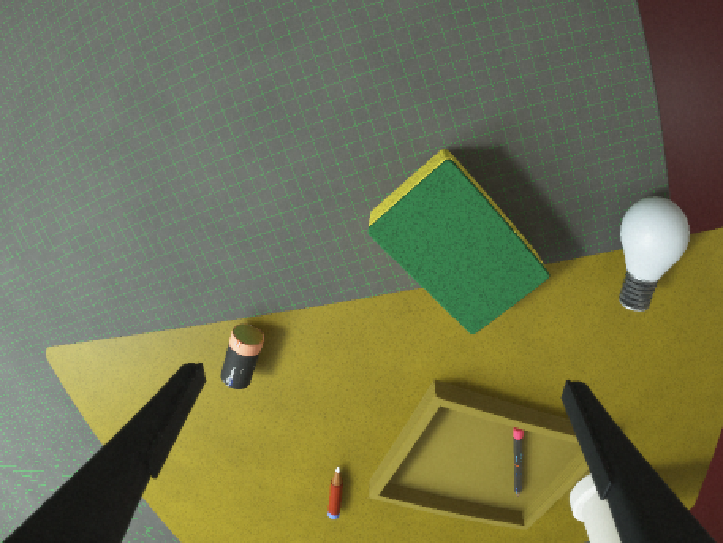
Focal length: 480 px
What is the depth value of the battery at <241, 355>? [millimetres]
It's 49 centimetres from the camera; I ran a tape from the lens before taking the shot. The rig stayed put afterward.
490 mm
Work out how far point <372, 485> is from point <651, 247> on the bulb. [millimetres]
454 mm
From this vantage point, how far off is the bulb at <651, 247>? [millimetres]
370 mm
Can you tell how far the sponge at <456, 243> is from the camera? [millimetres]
399 mm
